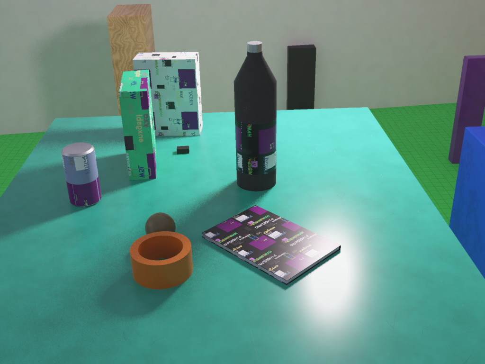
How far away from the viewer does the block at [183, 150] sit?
About 56.5 in.
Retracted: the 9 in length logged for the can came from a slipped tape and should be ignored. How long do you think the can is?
About 5.2 in.
